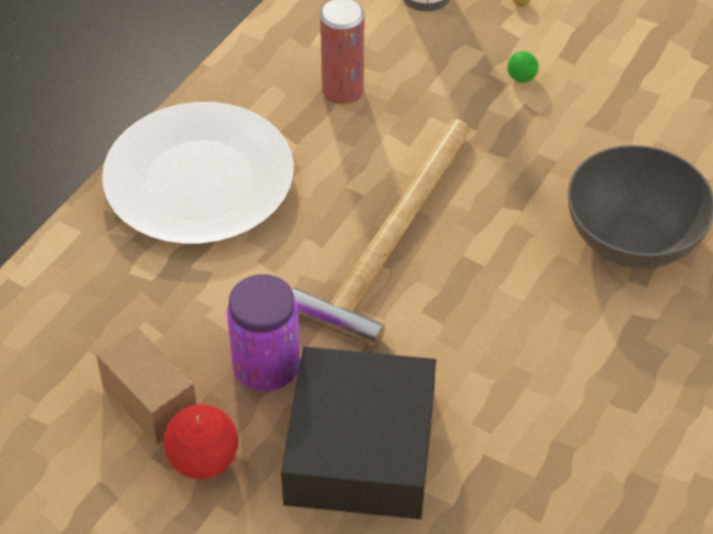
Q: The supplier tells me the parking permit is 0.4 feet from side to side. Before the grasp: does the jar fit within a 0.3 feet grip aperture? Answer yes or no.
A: Yes.
